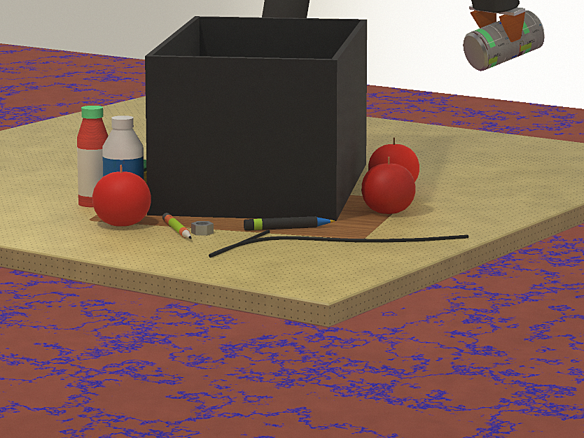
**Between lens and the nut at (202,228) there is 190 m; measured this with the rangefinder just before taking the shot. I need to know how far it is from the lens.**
That 190 m doesn't fit this picture. I'd estimate 3.08 m.

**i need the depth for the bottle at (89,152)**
3.23 m

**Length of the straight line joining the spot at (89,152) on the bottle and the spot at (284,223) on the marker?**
0.31 m

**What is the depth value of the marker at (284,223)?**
3.11 m

